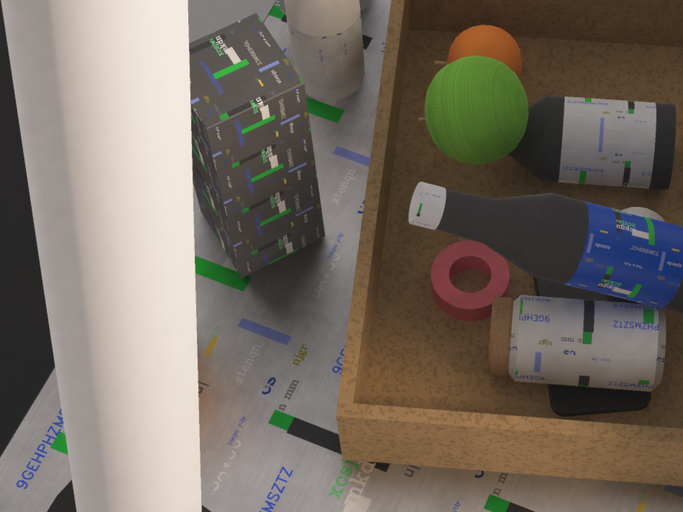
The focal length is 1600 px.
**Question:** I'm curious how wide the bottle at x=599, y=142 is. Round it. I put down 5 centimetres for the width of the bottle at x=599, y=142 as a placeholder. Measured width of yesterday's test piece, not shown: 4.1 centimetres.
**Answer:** about 7 centimetres

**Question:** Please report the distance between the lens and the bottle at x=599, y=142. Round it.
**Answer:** about 121 centimetres

